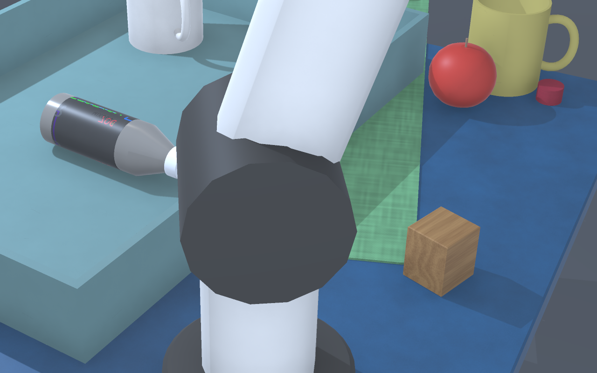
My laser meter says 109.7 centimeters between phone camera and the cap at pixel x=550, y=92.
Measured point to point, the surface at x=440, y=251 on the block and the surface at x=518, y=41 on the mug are 34.4 centimeters apart.
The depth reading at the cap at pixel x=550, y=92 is 109.7 centimeters.
